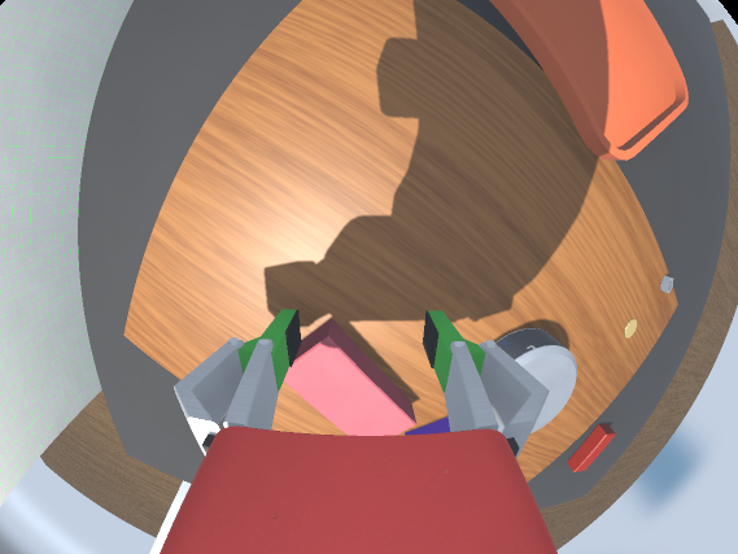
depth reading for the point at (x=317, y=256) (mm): 166
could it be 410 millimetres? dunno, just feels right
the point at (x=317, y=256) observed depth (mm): 166
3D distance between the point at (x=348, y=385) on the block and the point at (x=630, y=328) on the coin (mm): 273
